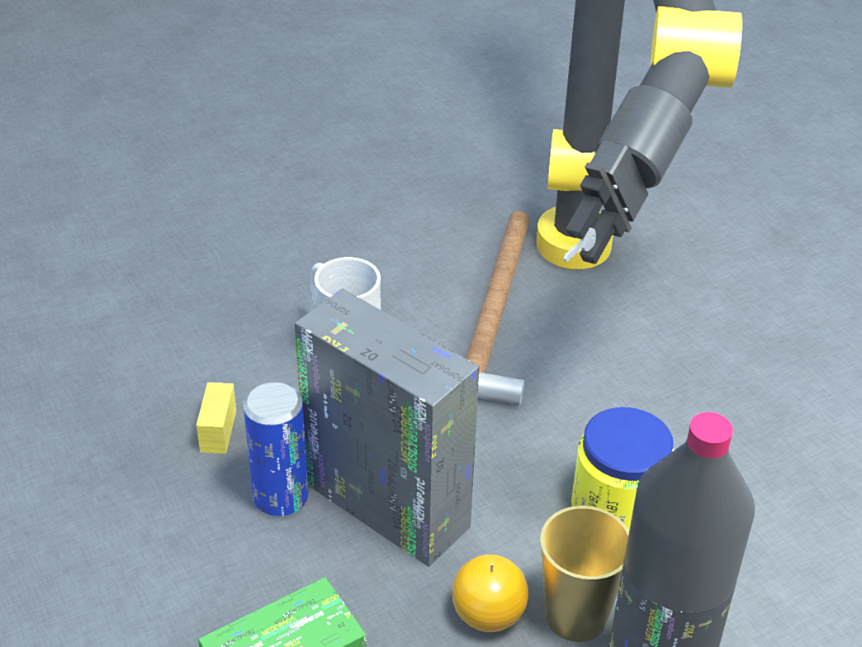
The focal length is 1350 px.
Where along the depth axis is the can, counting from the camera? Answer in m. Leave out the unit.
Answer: 1.215
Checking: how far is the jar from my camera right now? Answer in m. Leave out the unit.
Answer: 1.21
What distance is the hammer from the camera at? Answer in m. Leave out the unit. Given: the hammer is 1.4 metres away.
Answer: 1.4
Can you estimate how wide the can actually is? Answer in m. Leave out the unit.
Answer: 0.049
